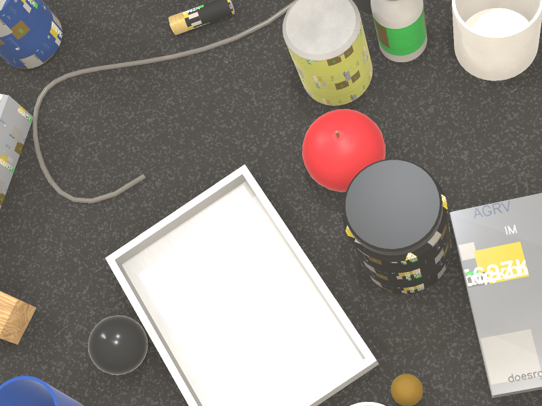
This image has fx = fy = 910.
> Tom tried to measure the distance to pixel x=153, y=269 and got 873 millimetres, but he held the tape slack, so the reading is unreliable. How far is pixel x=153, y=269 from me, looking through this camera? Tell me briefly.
920 millimetres.
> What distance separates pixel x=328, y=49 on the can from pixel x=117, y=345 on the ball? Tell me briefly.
Straight line: 337 millimetres.
